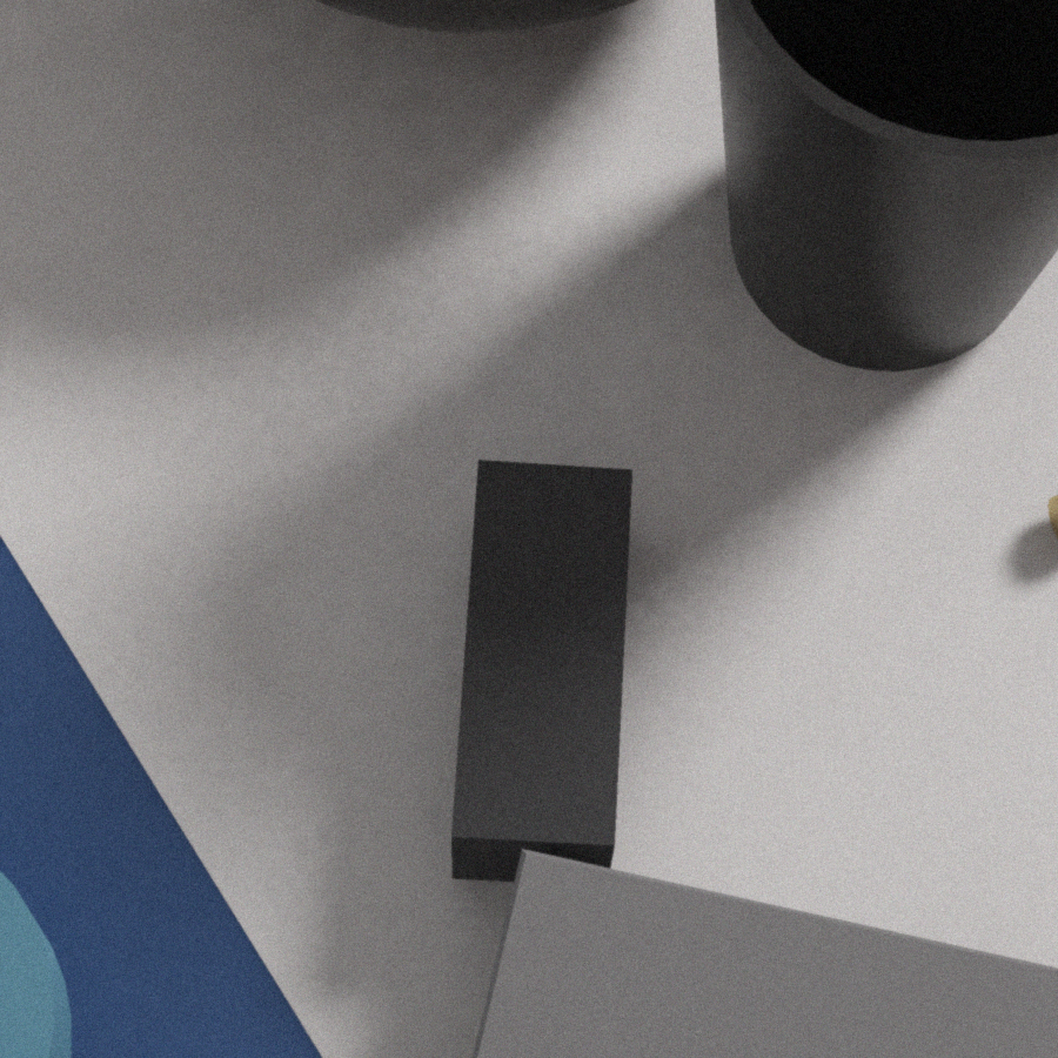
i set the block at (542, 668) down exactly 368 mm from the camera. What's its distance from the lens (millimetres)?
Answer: 368 mm
